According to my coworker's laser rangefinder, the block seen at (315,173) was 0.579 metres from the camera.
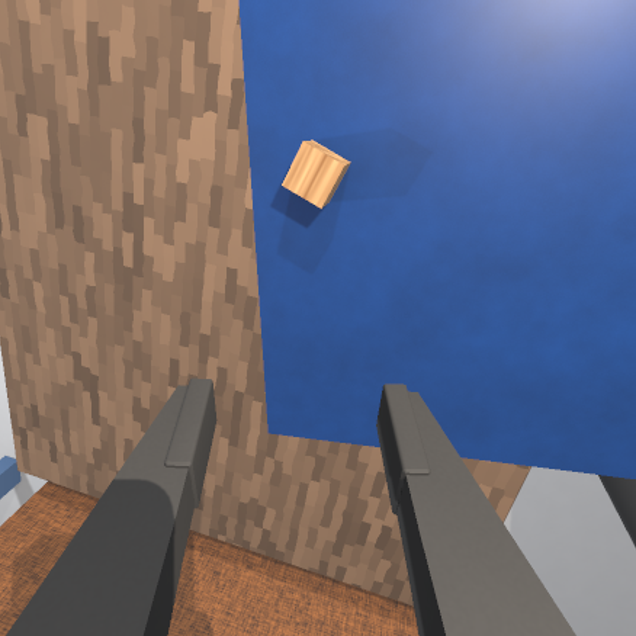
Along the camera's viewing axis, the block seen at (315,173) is 0.579 metres out.
